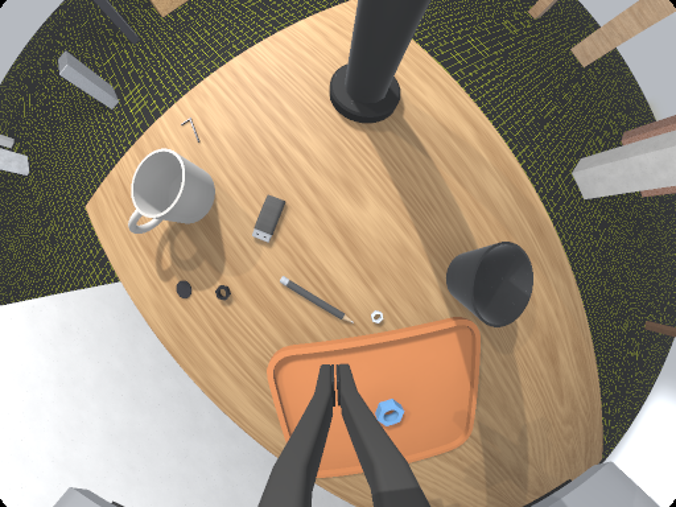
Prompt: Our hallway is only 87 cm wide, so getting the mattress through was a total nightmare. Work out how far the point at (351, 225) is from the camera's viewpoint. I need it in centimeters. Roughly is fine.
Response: 30 cm

